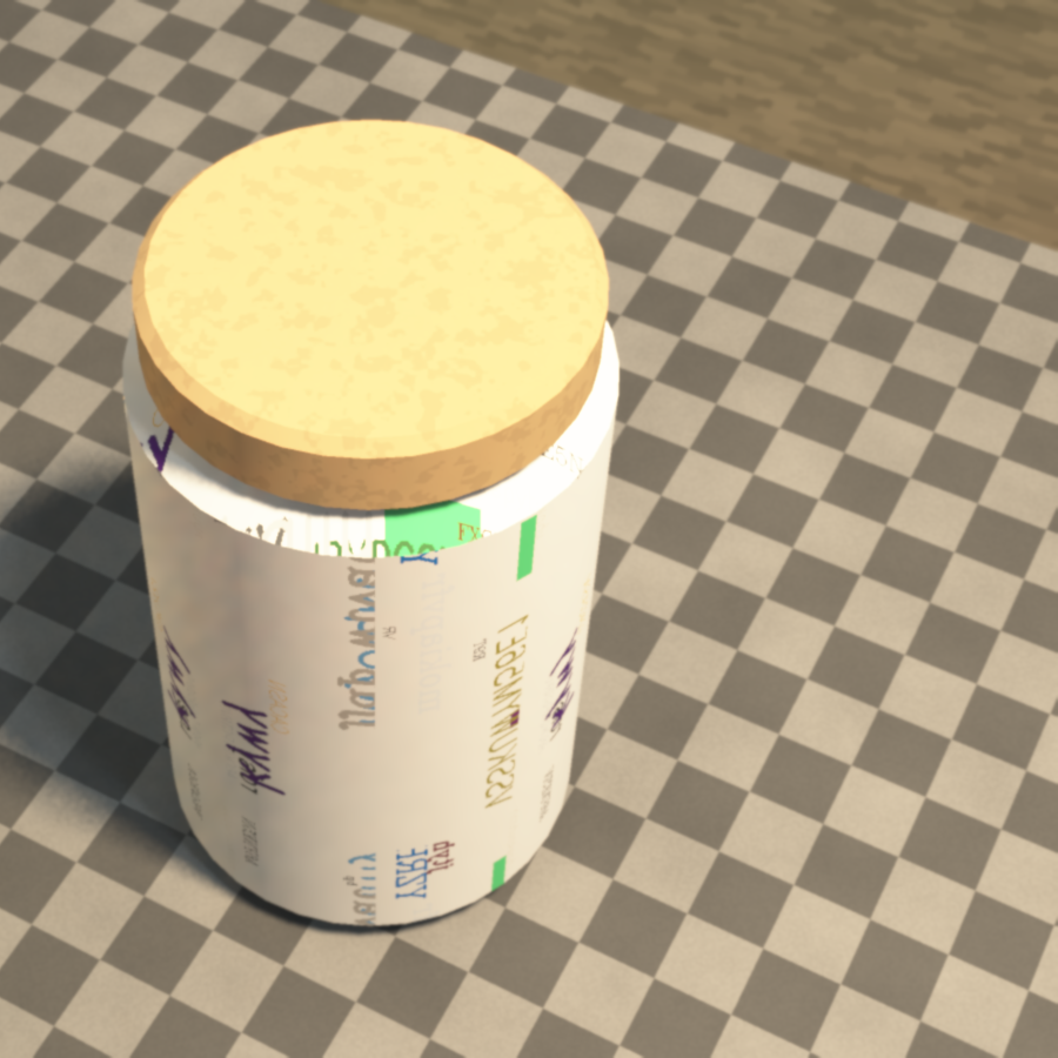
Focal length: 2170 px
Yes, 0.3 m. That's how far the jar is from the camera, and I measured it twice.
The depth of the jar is 0.3 m.
